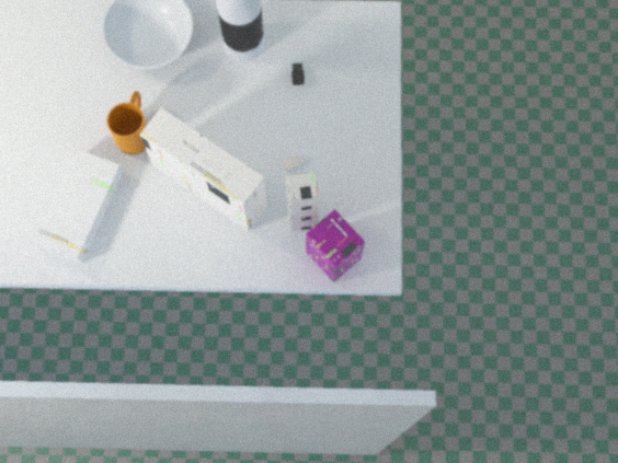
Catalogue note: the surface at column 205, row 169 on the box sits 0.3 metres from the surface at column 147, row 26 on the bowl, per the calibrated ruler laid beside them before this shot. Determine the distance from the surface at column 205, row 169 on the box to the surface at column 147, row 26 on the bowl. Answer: 0.3 metres
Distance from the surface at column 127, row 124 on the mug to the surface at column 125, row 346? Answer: approximately 0.66 metres
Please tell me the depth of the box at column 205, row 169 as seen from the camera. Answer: approximately 1.31 metres
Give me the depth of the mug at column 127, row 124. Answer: approximately 1.45 metres
